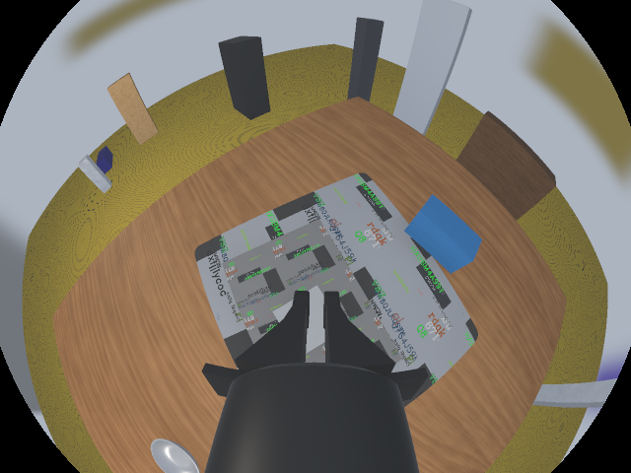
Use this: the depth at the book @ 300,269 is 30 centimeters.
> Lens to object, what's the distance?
30 centimeters
